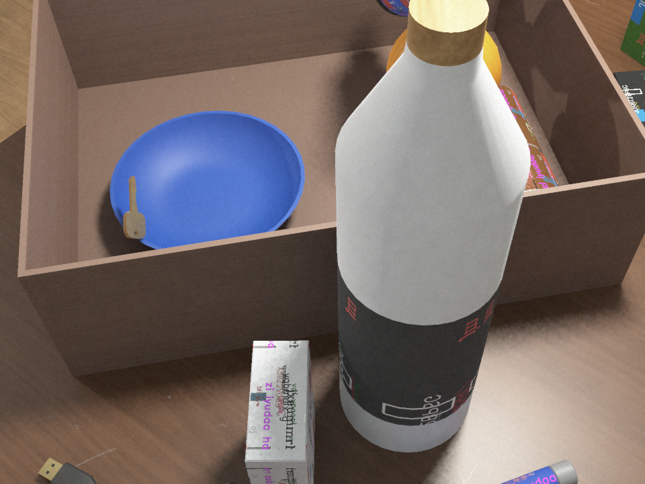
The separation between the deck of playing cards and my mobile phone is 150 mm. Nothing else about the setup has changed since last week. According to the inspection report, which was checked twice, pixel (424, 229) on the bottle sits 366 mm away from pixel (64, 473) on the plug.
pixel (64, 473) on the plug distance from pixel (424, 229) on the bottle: 366 mm
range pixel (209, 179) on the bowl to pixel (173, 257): 230 mm
